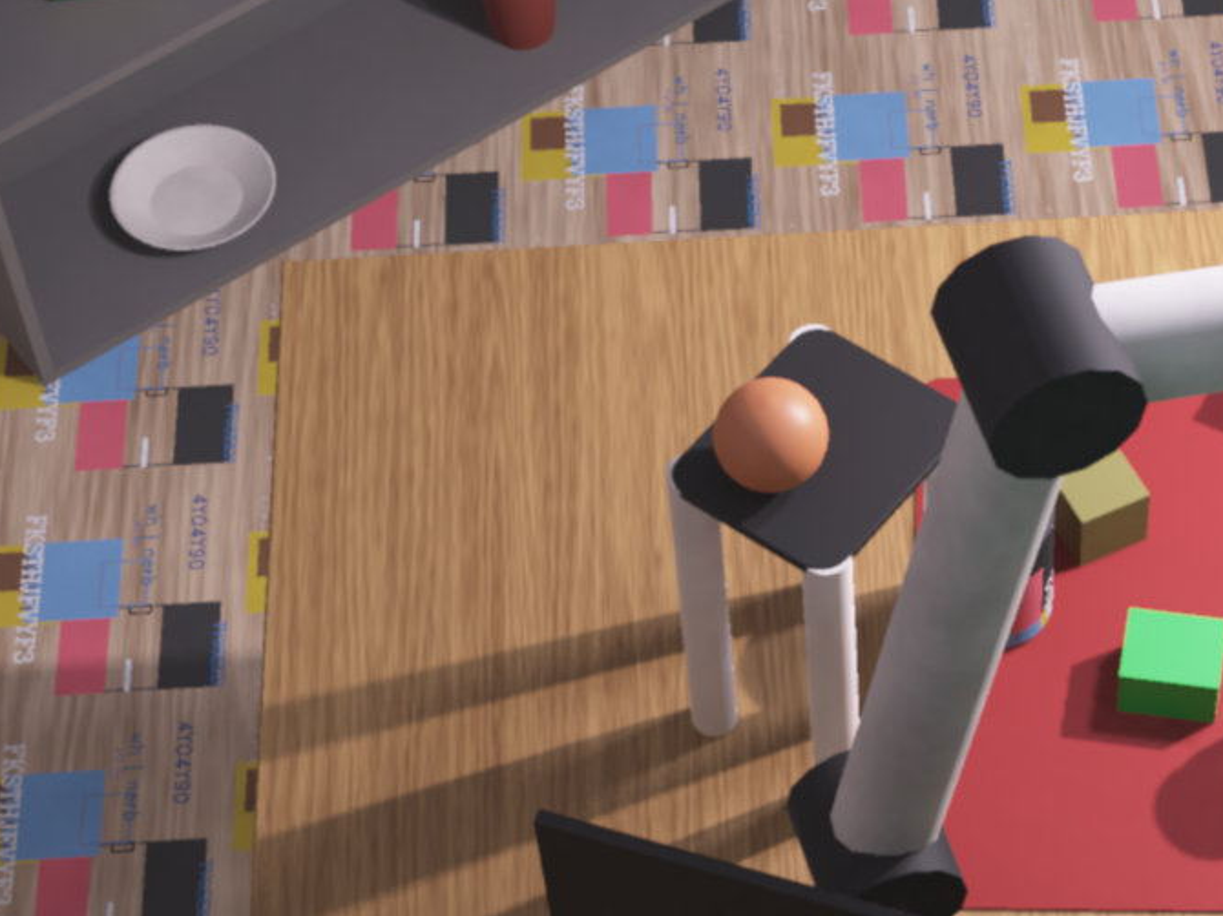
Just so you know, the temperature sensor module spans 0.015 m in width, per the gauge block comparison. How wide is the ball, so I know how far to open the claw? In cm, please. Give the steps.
Depth ~ 213.8 cm
Endpoints: (714, 435), (825, 435)
Size in pixels = 825 - 714 = 111 px
Focal length ~ 3710 px
Real size = depth * size in pixels / focal length = 213.8 * 111 / 3710 = 6.4 cm
